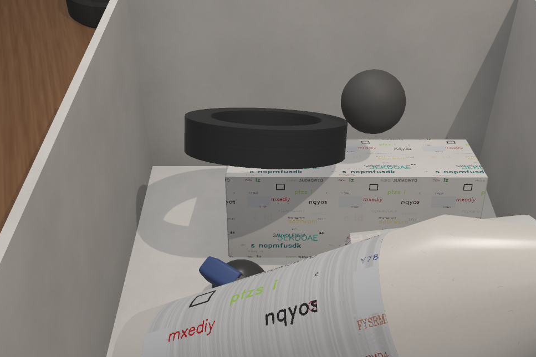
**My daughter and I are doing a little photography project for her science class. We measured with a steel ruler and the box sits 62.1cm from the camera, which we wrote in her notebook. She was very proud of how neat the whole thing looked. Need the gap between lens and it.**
The depth is 62.1cm.

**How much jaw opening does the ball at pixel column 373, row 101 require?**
5.6cm wide.

